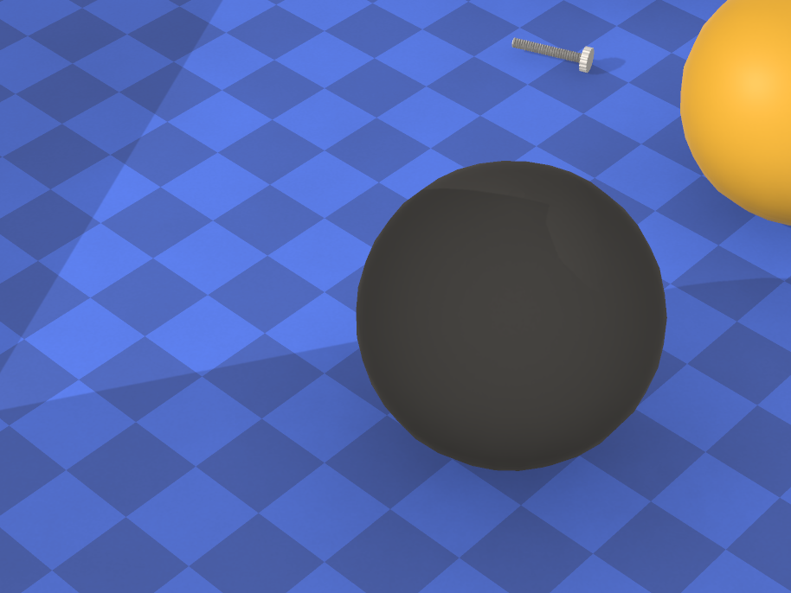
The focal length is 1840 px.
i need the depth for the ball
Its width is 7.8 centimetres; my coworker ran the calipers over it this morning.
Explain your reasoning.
True span ≈ 7.8 cm (your figure)
Endpoints: (401, 205), (620, 423)
Span in the image = √((620 − 401)² + (423 − 205)²) = 309 px
Depth = focal length × true span ÷ span in the image = 1840 × 7.8 ÷ 309 = 46.4 cm
